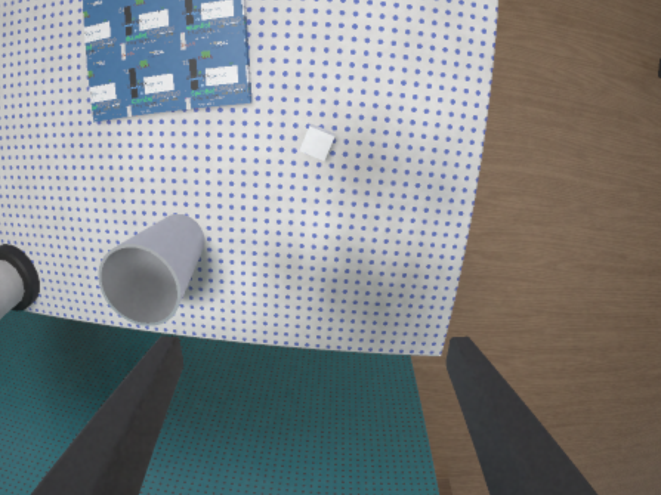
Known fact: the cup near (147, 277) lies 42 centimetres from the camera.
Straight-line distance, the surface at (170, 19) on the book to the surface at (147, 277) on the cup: 26 centimetres.
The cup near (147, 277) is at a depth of 42 centimetres.
